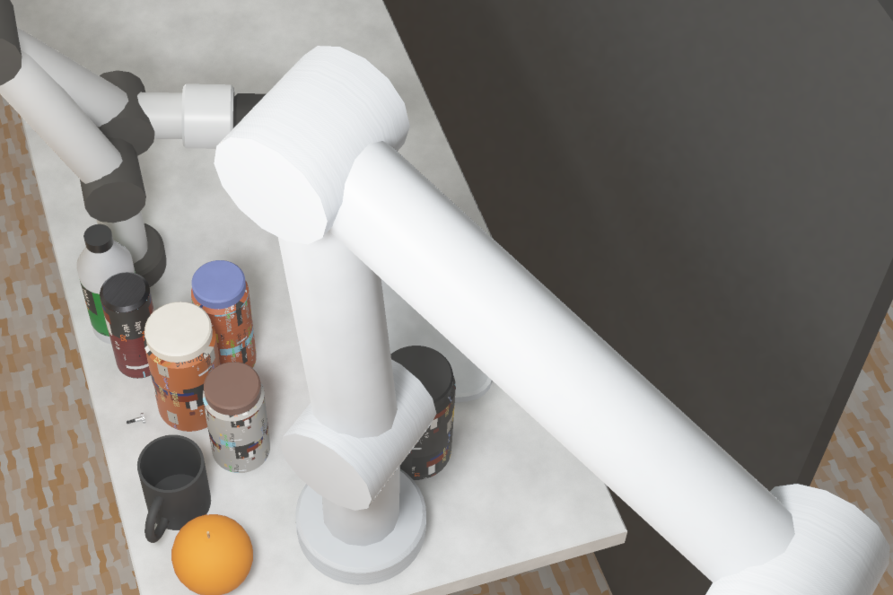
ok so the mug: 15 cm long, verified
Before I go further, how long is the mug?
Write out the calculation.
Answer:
Physical size = 15.0 cm, as given
No estimate is needed, so the answer is 15.0 cm.
